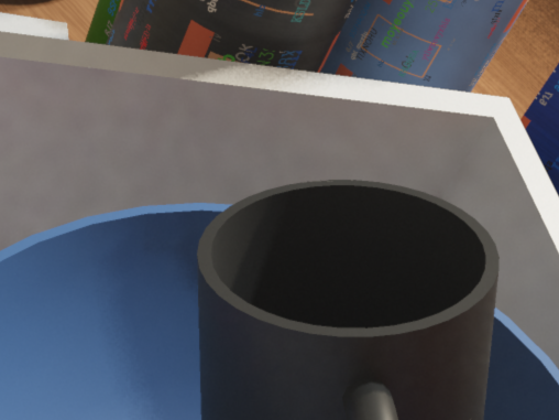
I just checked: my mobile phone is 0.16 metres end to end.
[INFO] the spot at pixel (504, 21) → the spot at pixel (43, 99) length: 0.18 metres.
